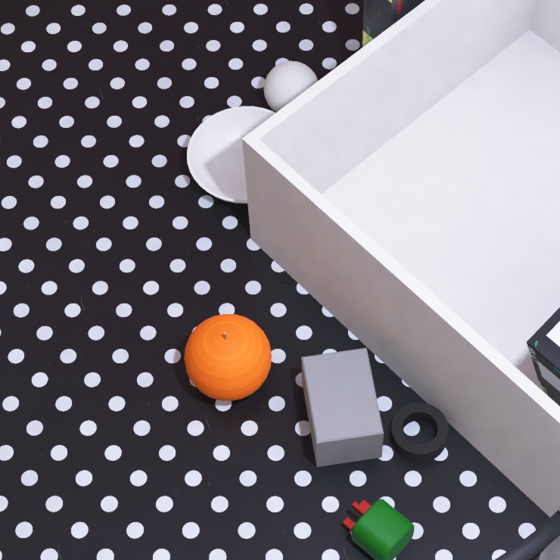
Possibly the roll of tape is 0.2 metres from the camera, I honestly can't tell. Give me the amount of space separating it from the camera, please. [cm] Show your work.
Actual size ≈ 5.0 cm
Opposite edges: (391, 432), (447, 432)
Size in the image = 447 - 391 = 56 px
Focal length ≈ 1490 px
Depth = focal length · actual size / size in the image = 1490 · 5.0 / 56 = 133.0 cm
